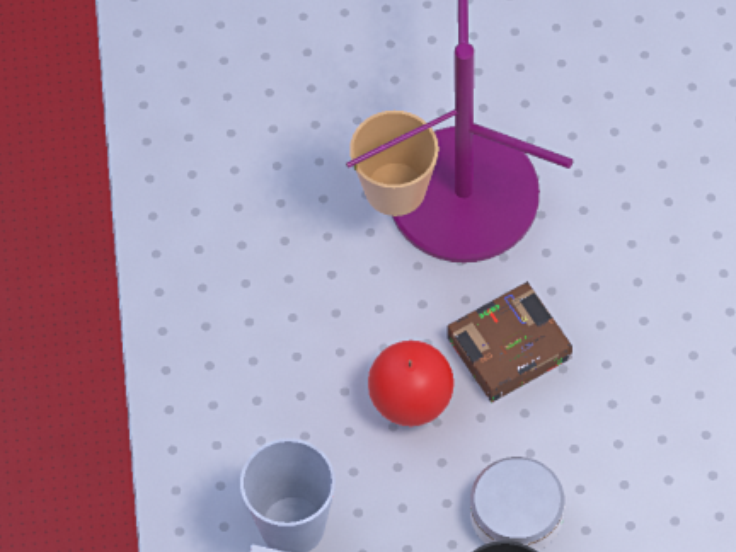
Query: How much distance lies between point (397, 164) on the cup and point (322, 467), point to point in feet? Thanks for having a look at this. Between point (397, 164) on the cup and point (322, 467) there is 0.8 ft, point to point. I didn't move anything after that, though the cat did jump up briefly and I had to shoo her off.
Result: I get 0.8 ft.
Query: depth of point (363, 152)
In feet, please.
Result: 8 ft from the camera.
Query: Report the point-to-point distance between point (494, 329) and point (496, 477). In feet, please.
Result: 0.4 ft
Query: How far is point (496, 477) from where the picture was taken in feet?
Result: That's 7.9 ft.
